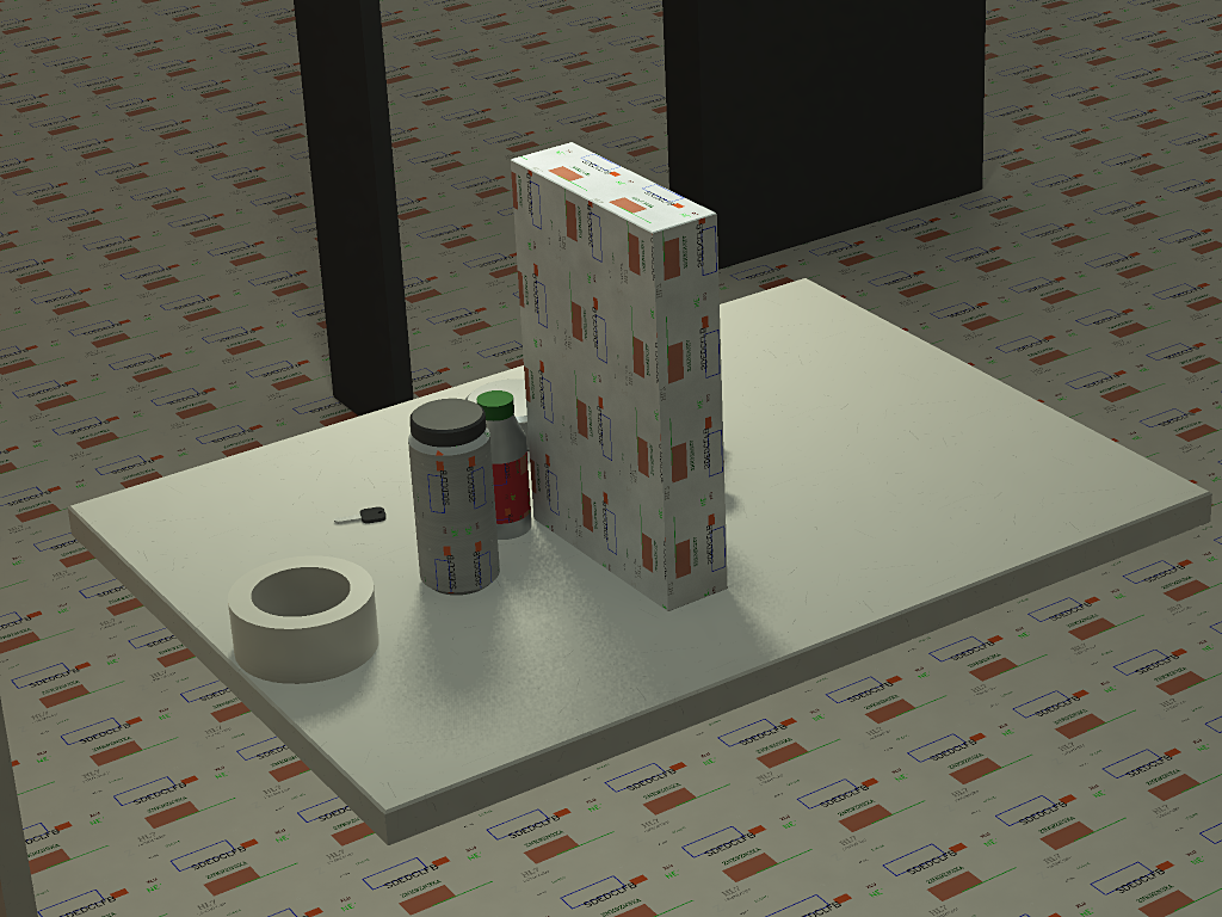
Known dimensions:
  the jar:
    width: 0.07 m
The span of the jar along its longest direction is 0.17 m.
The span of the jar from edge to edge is 0.07 m.
